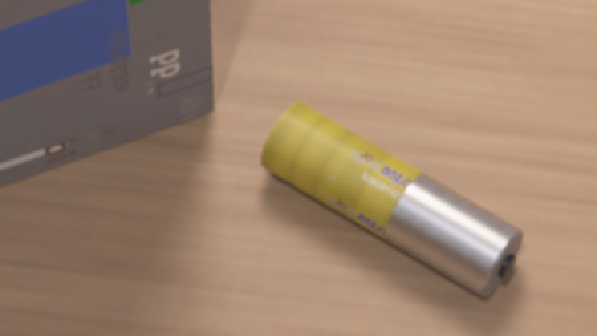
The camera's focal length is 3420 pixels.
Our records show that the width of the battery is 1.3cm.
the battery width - 1.3cm
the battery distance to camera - 58.6cm
